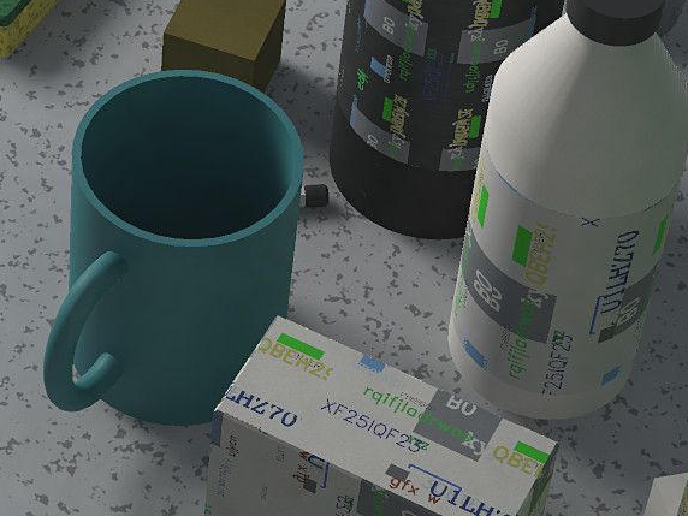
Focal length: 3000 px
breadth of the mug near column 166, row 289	8 cm
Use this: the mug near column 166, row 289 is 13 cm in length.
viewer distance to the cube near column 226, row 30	117 cm
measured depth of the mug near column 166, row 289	103 cm
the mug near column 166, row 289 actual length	13 cm
